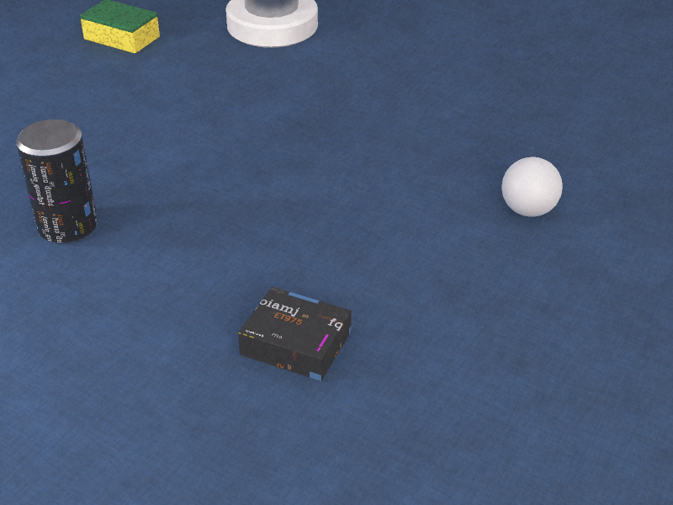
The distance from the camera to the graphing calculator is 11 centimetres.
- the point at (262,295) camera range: 99.6 centimetres
